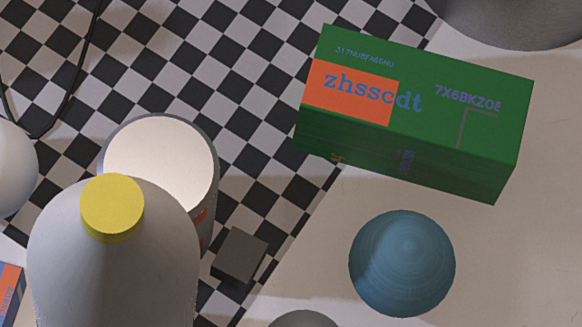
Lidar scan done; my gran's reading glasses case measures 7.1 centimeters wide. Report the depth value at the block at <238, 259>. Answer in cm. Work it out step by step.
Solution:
Physical size ≈ 2.8 cm
Edges: (219, 249), (257, 269)
Size in the image = √((257 − 219)² + (269 − 249)²) = 43 px
Focal length ≈ 1680 px
Depth = focal length × physical size ÷ size in the image = 1680 × 2.8 ÷ 43 = 109.4 cm
